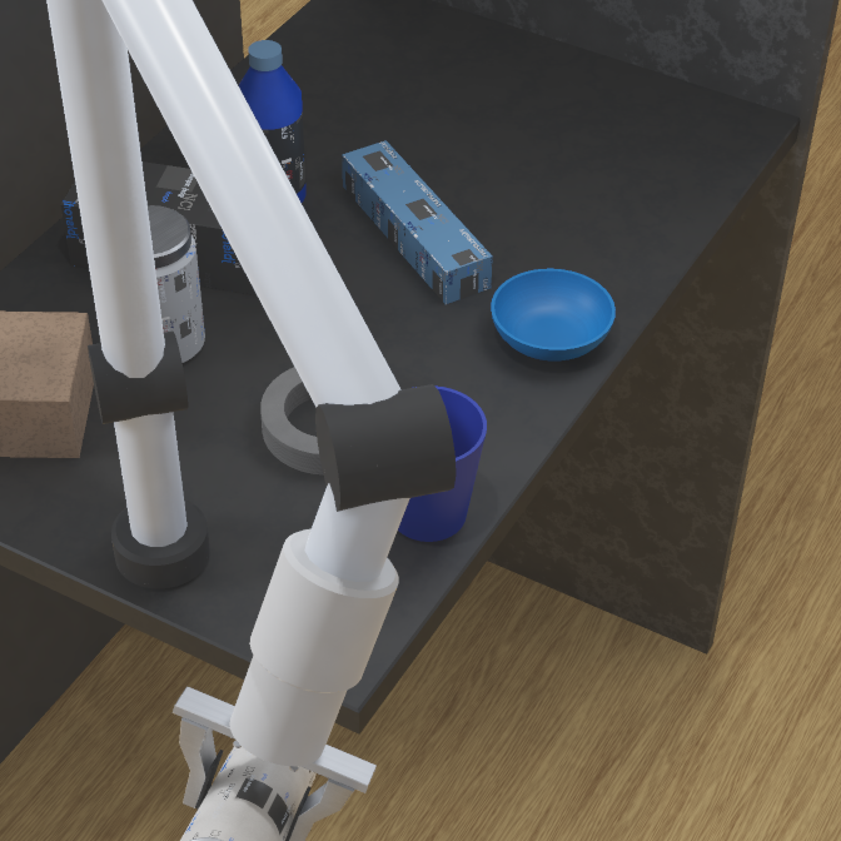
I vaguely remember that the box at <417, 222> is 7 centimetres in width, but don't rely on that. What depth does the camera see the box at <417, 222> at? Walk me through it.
Actual size: about 6.0 cm
Edge pixels: (391, 243), (441, 200)
Size in pixels = sqrt((441 - 391)^2 + (243 - 200)^2) = 66 px
Focal length: about 1860 px
Depth = focal length * actual size / size in pixels = 1860 * 6.0 / 66 = 169.1 cm
